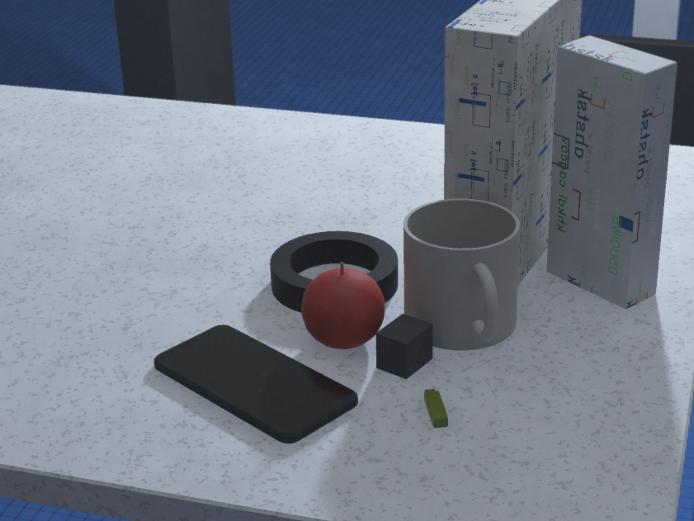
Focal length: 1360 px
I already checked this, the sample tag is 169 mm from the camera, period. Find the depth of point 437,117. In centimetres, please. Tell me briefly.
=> Roughly 376.9 centimetres.
